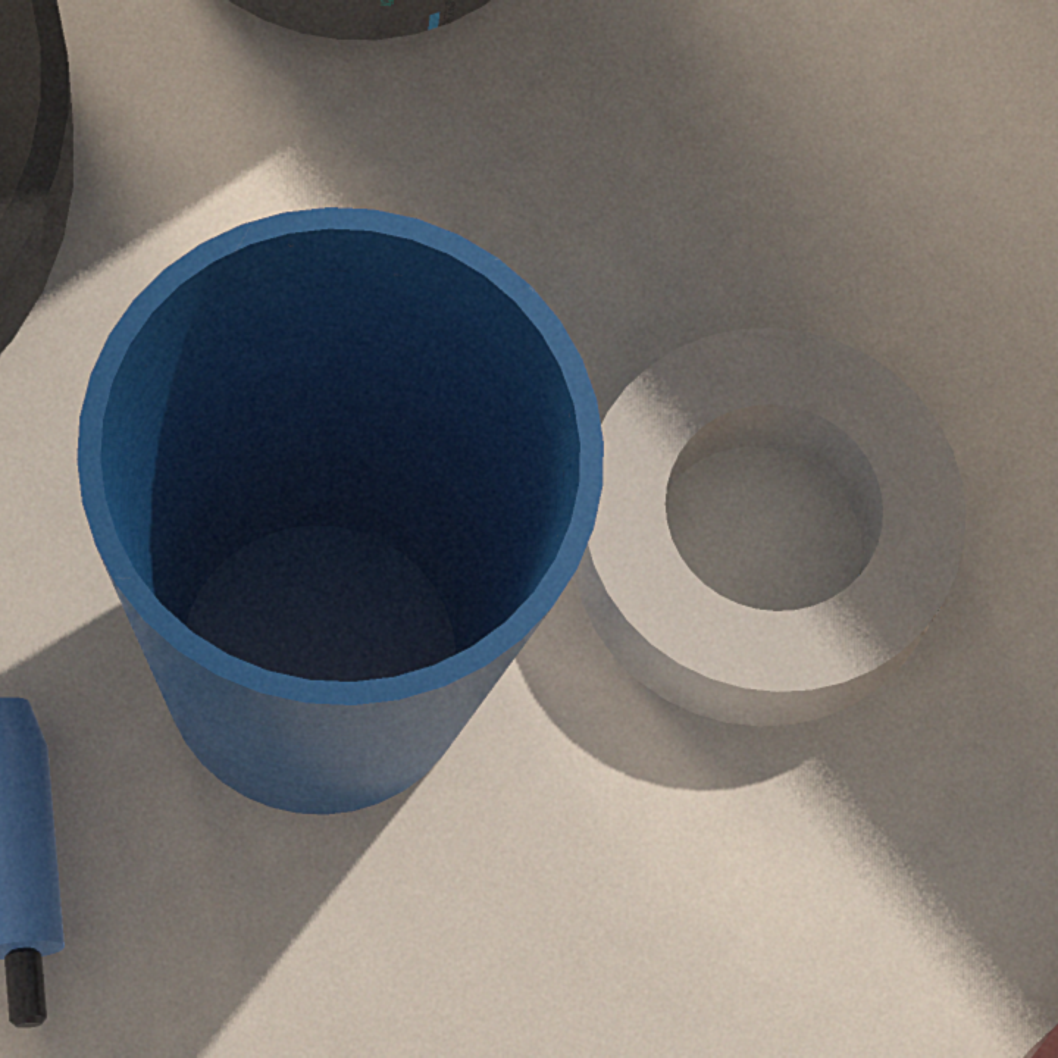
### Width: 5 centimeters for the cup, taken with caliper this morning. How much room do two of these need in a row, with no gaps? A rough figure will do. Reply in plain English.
That would be 10 centimeters.

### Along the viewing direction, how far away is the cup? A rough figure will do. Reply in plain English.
The camera is separated from the cup by 44 centimeters.

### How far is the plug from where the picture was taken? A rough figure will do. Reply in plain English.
The depth at the plug is 43 centimeters.

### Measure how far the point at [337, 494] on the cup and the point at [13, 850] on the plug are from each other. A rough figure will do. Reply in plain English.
Going straight from the point at [337, 494] on the cup to the point at [13, 850] on the plug covers 5 centimeters.

